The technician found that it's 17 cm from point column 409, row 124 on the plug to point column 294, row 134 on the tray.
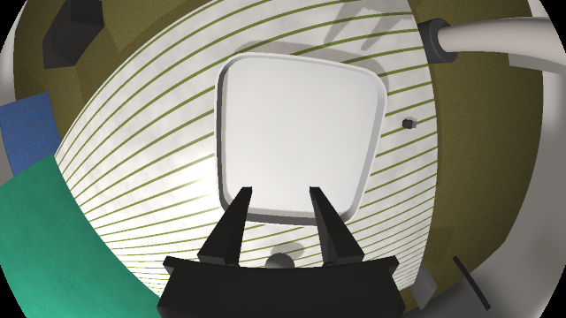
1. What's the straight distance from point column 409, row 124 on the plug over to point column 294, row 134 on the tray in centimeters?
17
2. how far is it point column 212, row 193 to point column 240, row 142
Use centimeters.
9.9
